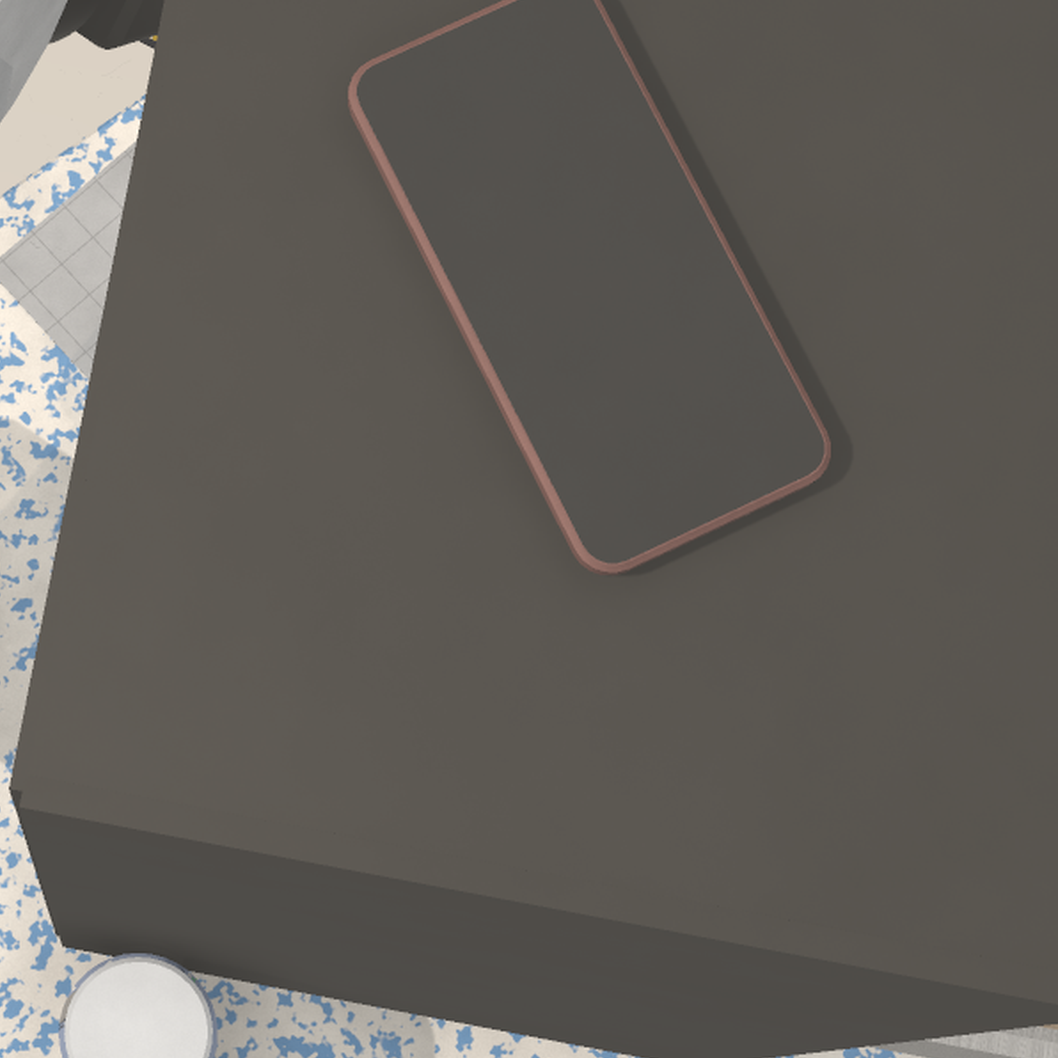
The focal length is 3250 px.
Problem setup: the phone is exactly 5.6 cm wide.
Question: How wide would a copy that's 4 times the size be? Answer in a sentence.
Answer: It works out to 22.4 cm.

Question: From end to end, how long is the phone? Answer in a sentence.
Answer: The longest visible dimension of the phone is 11.6 cm.

